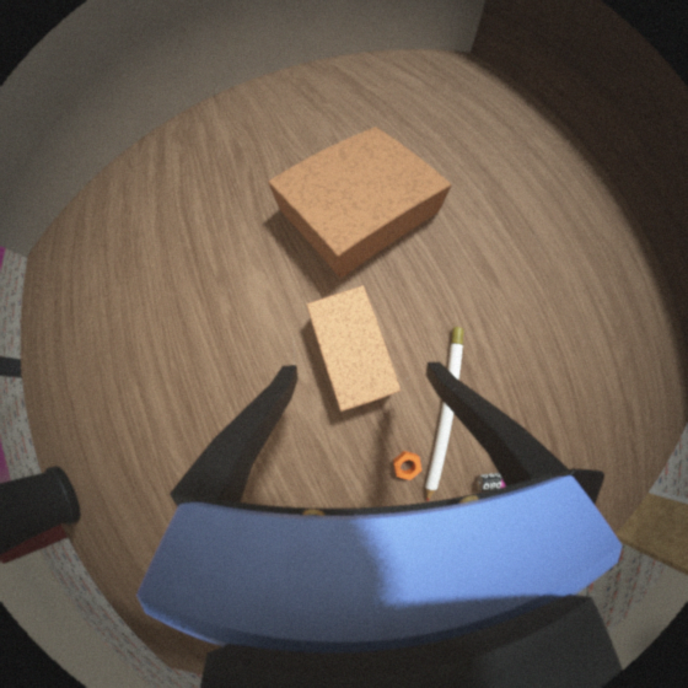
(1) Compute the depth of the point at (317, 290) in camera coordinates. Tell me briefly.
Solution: The camera is separated from the point at (317, 290) by 21.5 centimeters.
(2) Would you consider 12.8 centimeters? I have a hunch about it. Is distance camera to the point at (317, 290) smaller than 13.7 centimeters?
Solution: no
